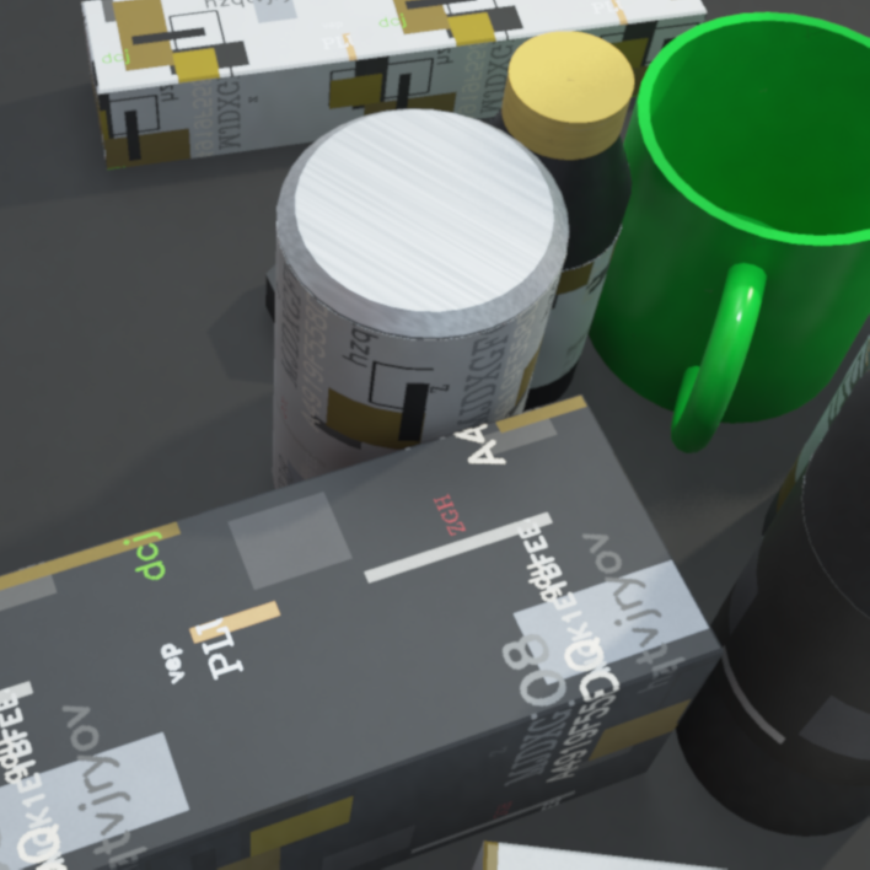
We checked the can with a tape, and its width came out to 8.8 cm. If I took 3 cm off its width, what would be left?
5.8 cm.
